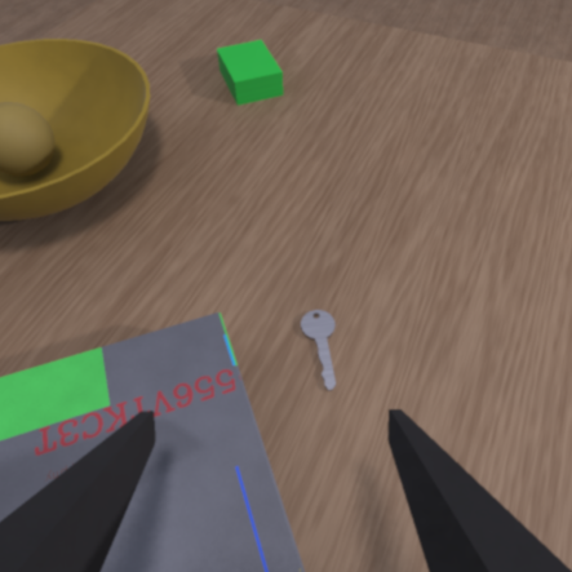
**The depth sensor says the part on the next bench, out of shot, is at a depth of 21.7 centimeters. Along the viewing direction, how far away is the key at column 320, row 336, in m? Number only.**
0.288

